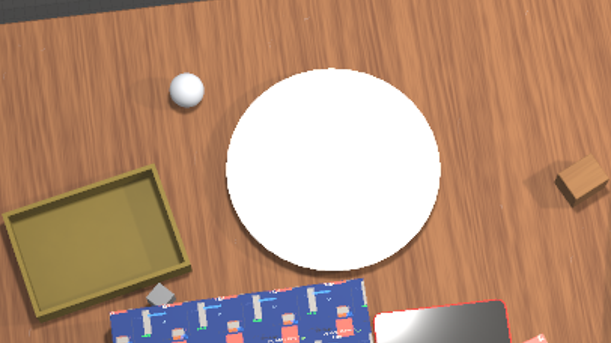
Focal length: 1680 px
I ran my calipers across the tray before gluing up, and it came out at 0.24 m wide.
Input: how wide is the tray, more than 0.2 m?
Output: Yes.
